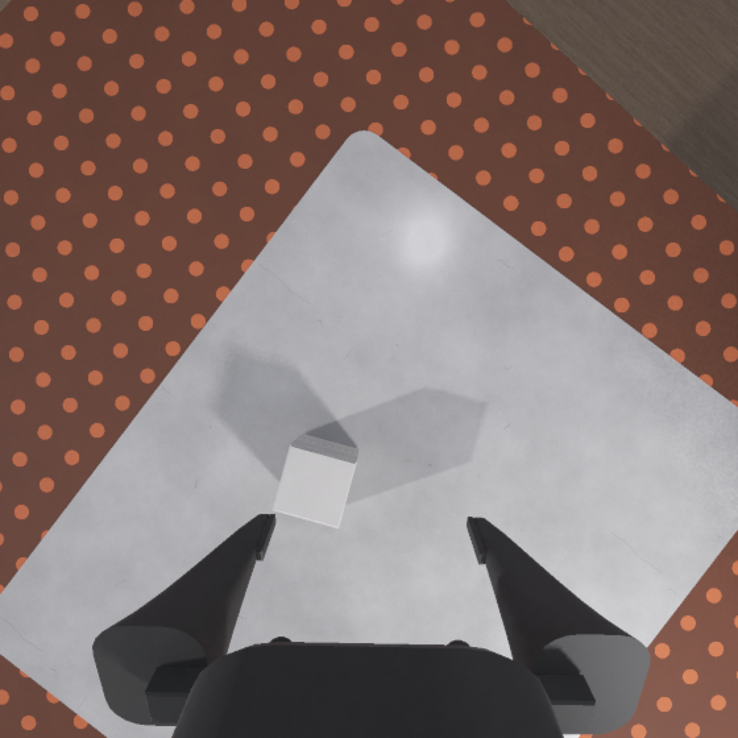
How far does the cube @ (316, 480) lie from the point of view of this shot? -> 23.2cm
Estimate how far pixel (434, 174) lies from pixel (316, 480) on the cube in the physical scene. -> 21.6cm
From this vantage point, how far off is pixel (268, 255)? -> 27.3cm
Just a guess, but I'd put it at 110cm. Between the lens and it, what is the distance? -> 27.3cm
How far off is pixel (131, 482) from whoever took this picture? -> 27.4cm
